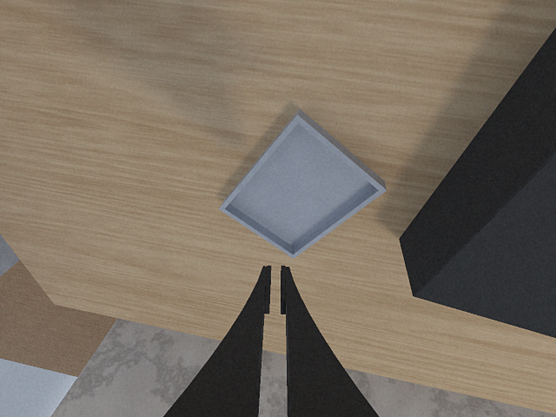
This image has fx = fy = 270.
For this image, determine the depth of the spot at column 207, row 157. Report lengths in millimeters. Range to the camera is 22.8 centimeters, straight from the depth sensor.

228 mm.

